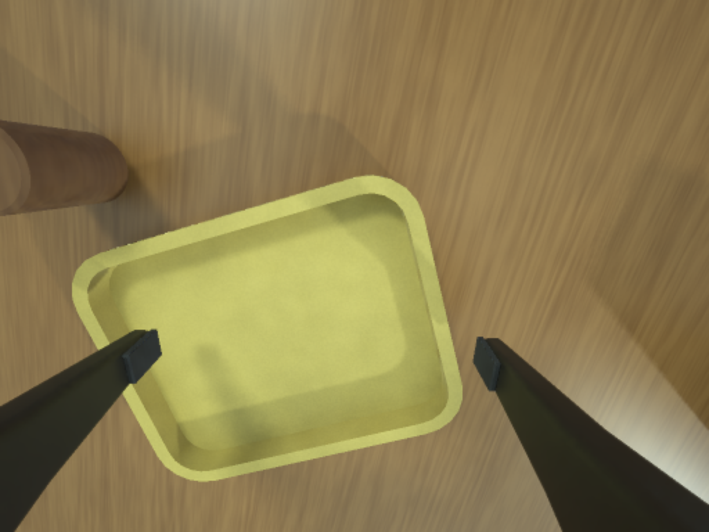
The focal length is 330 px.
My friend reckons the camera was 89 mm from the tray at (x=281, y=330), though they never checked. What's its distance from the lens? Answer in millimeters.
129 mm.
